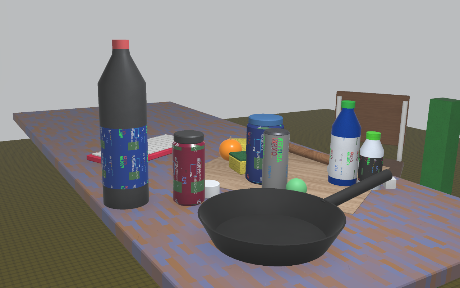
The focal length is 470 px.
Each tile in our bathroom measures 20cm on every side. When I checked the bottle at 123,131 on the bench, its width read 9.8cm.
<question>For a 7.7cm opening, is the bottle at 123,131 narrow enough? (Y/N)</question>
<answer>N</answer>
